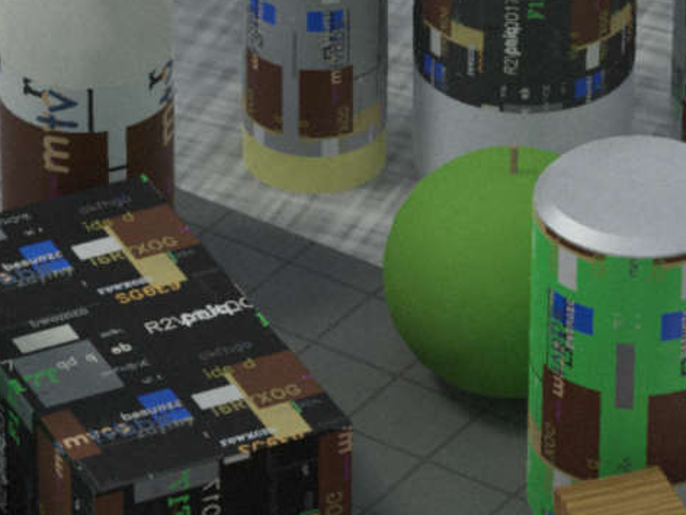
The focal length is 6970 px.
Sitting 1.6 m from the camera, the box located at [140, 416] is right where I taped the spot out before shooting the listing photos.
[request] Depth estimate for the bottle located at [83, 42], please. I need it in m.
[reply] 1.66 m
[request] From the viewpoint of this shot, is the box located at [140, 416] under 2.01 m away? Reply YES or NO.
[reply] YES
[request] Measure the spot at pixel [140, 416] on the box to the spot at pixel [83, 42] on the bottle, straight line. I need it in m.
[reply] 0.11 m
